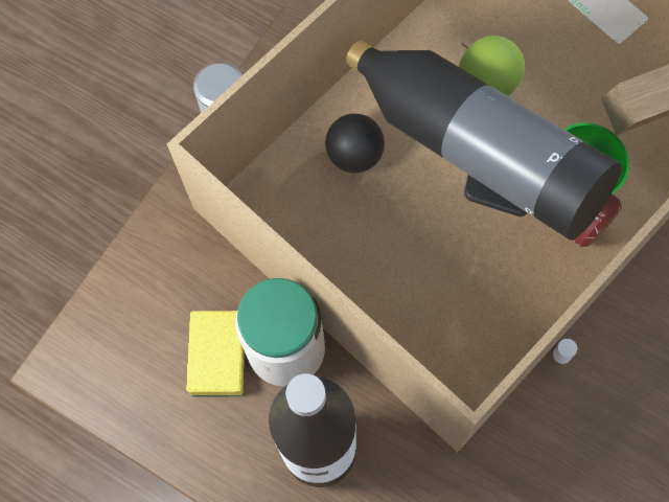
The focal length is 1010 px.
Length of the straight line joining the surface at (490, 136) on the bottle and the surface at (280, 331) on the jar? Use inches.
10.9
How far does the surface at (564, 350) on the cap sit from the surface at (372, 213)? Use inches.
10.3
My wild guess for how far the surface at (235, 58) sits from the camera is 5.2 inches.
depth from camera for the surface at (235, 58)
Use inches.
79.1
